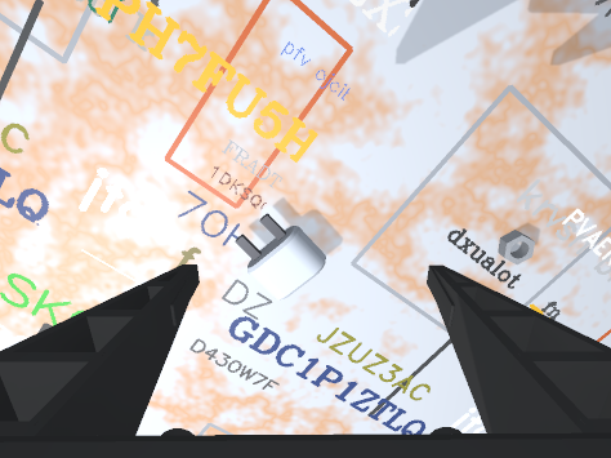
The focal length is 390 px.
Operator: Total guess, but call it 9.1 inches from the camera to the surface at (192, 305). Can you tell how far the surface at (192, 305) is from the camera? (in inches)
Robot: Roughly 11.2 inches.
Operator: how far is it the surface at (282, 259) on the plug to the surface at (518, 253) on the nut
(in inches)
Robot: Roughly 6.4 inches.
